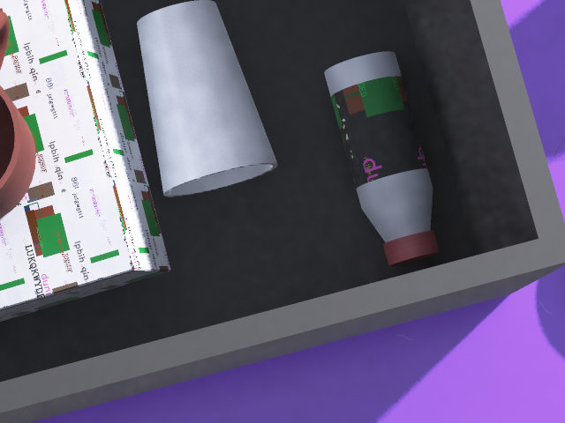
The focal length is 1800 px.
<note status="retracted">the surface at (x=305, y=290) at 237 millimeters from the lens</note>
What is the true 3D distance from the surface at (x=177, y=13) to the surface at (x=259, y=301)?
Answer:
Around 175 millimeters
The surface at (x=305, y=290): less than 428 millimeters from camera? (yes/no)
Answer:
No
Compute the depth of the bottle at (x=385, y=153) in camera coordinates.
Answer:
Around 1022 millimeters
